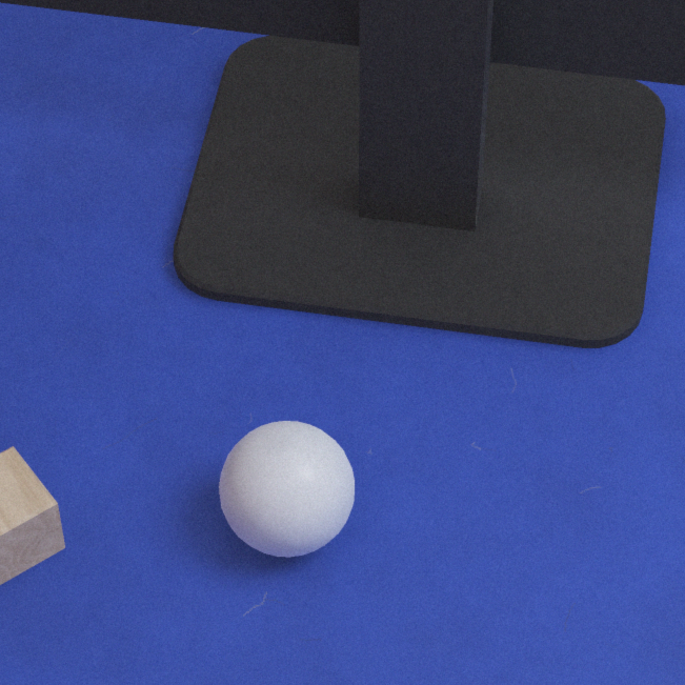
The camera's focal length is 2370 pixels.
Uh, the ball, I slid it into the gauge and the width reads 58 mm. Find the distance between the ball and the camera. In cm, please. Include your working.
True size = 5.8 cm (your figure)
Endpoints: (219, 488), (354, 488)
Apparent size = 354 - 219 = 135 px
Distance = focal length * true size / apparent size = 2370 * 5.8 / 135 = 101.8 cm
